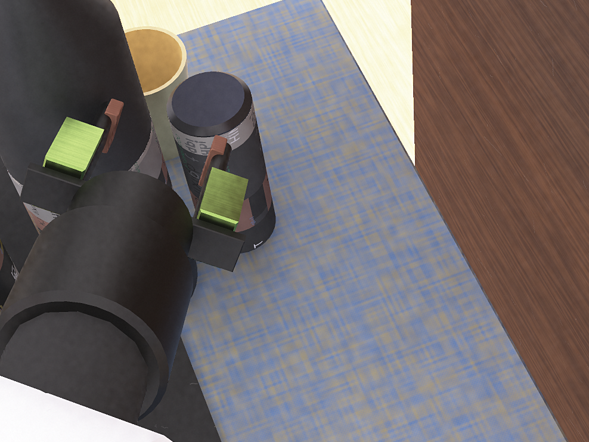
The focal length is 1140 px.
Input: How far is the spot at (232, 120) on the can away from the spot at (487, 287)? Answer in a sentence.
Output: I'd say 46.8 cm.
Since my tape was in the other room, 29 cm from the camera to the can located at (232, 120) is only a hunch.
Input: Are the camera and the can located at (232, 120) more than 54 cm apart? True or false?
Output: true
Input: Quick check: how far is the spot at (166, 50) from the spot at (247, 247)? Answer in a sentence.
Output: It's about 15.8 cm.
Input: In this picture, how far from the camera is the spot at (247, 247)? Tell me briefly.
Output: Roughly 78.1 cm.
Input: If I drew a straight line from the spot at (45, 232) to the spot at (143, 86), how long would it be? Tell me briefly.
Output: Estimated: 38.9 cm.
